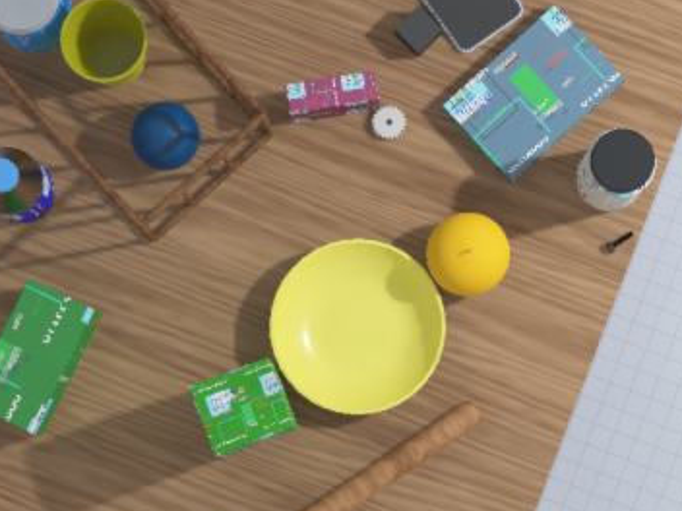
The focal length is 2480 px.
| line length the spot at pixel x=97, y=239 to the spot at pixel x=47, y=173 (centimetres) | 8 |
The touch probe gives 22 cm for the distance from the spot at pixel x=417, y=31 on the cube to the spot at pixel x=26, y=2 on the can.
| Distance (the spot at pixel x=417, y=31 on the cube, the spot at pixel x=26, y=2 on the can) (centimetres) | 22 |
